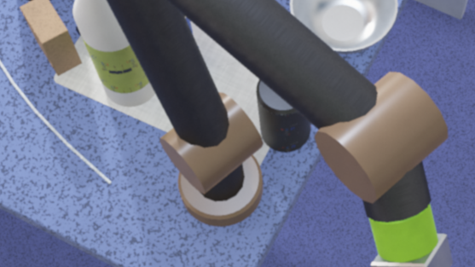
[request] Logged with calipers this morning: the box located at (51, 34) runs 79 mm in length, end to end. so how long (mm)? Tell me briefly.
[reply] The span of the box located at (51, 34) along its longest direction is 79 mm.
